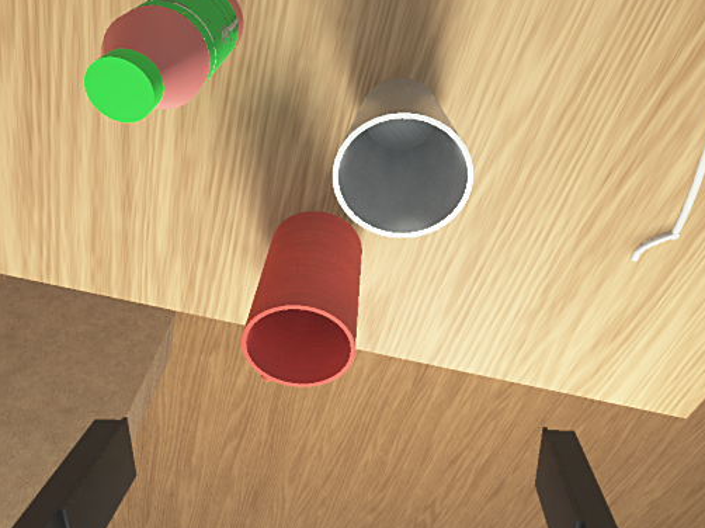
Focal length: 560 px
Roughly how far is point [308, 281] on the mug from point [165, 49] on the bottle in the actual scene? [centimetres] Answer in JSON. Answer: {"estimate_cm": 16.8}
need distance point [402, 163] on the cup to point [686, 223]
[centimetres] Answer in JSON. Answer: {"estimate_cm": 24}
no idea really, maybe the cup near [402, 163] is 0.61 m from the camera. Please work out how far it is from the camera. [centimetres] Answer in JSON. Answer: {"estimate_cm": 38.9}
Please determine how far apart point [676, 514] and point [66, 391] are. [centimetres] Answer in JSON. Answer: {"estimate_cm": 241.6}
